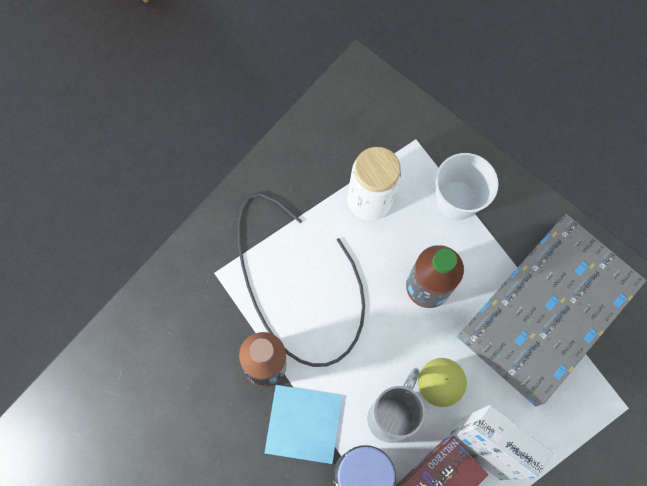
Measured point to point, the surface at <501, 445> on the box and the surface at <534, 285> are 28.2 centimeters apart.
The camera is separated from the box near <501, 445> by 100.7 centimeters.
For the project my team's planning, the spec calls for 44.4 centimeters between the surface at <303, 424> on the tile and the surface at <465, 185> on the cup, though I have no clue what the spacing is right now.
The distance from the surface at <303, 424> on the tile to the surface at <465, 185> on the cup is 43.1 centimeters.
